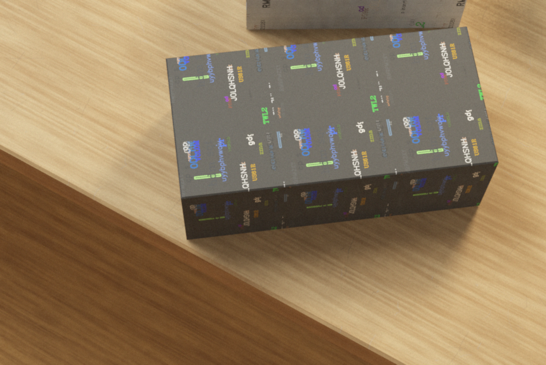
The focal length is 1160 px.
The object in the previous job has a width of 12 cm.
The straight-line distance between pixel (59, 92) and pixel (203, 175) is 14.6 cm.
